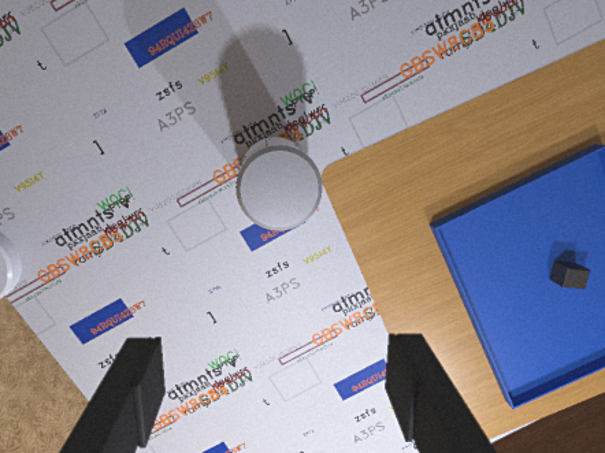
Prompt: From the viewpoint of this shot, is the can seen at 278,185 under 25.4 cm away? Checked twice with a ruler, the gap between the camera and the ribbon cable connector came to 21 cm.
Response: No.

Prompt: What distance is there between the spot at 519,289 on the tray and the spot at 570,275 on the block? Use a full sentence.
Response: The 3D distance between the spot at 519,289 on the tray and the spot at 570,275 on the block comes to 5.5 cm.

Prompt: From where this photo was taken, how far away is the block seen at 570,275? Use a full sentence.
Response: Seen from the camera, the block seen at 570,275 lies at a depth of 48.5 cm.

